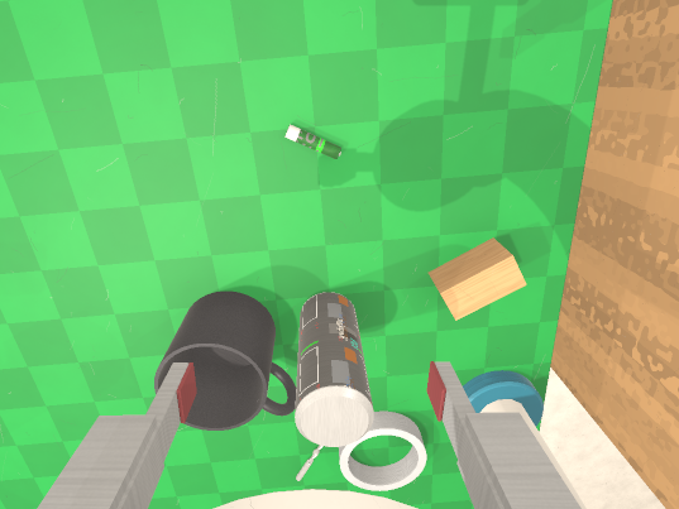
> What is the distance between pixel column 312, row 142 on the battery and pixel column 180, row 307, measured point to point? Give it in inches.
7.8
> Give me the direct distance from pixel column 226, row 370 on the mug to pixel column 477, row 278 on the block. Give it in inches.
9.9
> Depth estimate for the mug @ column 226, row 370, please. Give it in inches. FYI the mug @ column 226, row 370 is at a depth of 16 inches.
16
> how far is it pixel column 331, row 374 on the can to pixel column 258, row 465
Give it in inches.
10.6
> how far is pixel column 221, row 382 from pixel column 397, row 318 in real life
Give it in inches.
7.1
